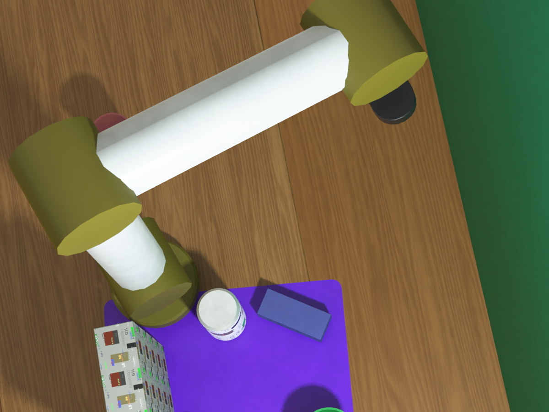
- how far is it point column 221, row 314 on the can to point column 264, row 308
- Approx. 0.1 m.
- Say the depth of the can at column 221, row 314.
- Approx. 1.9 m.
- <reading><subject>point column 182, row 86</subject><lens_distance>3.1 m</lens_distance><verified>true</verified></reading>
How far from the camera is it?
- 3.1 m.
